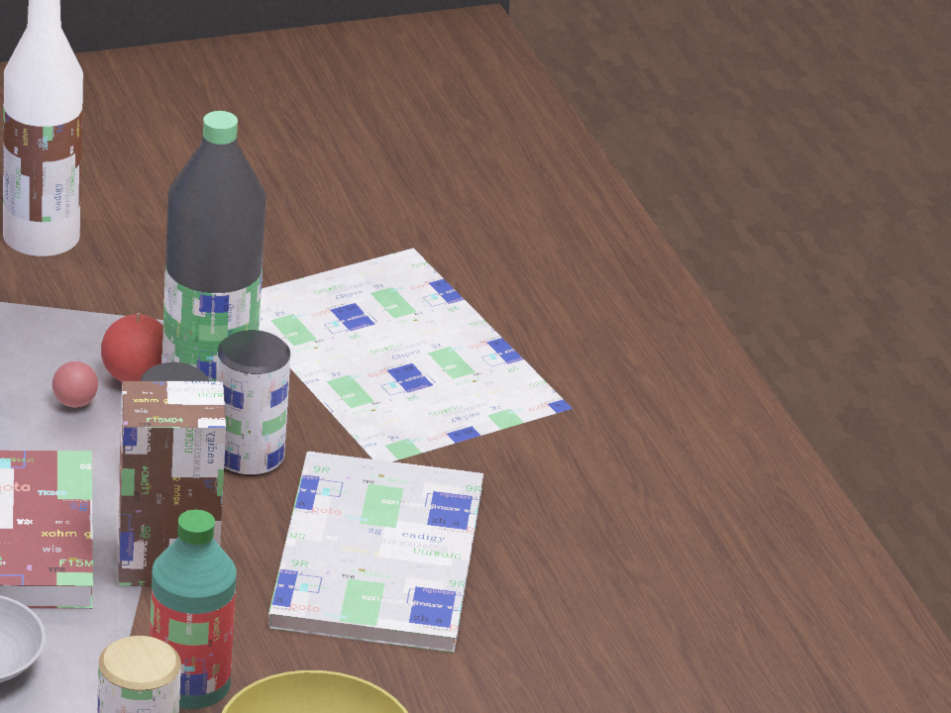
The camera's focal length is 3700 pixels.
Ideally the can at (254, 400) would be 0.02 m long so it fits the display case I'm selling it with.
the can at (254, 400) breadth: 0.06 m
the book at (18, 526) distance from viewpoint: 3.24 m
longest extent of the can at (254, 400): 0.13 m
